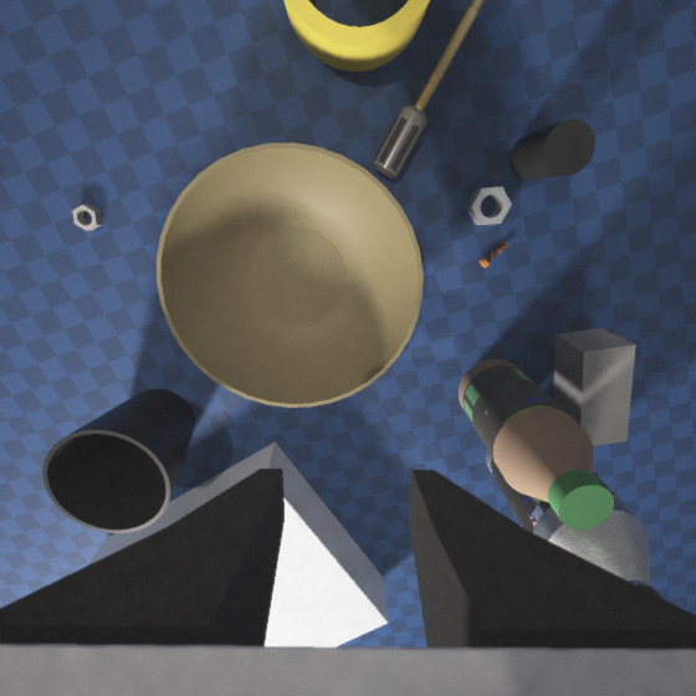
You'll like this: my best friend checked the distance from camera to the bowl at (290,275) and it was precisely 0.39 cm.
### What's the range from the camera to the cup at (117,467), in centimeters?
33.9 cm

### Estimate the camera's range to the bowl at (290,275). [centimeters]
Roughly 32.5 cm. The 0.39 cm figure must have the wrong number or unit.

